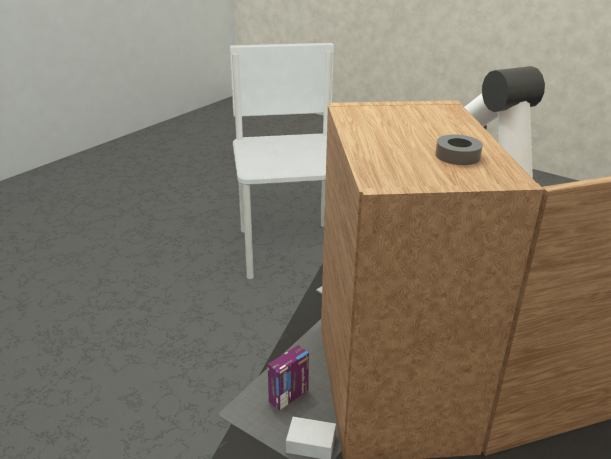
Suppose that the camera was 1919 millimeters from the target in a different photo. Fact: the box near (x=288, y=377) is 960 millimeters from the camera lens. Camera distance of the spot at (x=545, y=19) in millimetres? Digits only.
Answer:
2929
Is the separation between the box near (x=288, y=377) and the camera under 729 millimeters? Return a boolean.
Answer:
false
